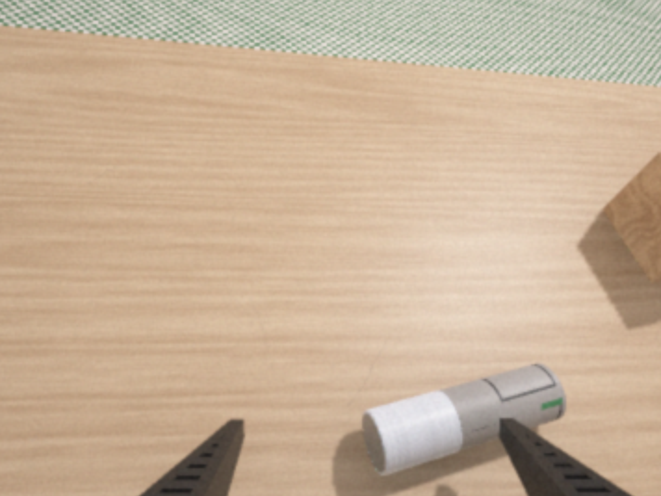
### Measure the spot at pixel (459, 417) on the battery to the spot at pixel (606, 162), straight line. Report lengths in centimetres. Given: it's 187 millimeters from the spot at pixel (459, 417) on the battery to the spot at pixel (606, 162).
18.7

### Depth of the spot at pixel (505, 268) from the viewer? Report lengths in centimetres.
22.9

